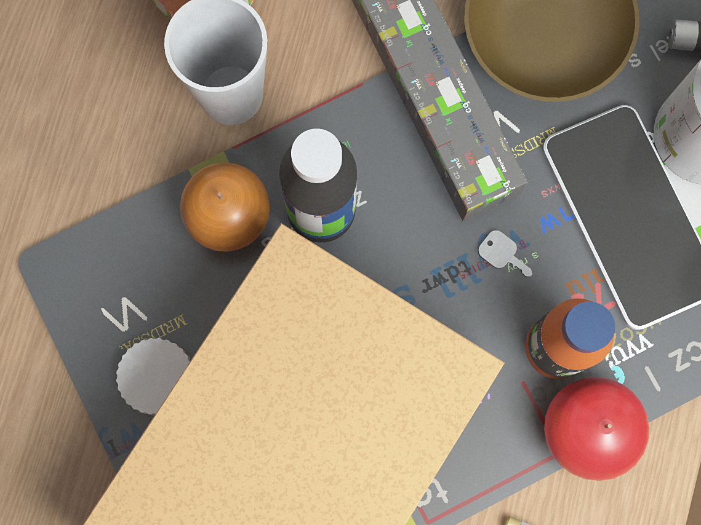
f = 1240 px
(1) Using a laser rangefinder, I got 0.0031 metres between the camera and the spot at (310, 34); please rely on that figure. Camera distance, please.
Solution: That 0.0031 metres doesn't fit this picture. I'd estimate 0.905 metres.
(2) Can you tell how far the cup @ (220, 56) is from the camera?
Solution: 0.878 metres.
